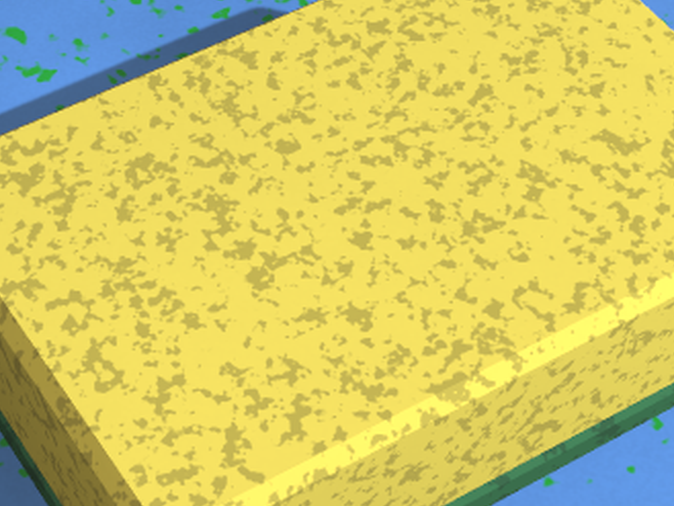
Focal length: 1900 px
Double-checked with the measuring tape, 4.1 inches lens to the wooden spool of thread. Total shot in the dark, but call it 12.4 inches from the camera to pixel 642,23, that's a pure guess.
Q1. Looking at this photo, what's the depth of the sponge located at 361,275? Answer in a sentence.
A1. I'd say 9.5 inches.

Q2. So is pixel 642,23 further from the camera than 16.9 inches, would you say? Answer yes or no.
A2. No

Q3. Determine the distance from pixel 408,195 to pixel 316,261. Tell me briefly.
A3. Close to 0.7 inches.

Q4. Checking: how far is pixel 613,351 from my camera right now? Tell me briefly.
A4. 9.7 inches from the camera.

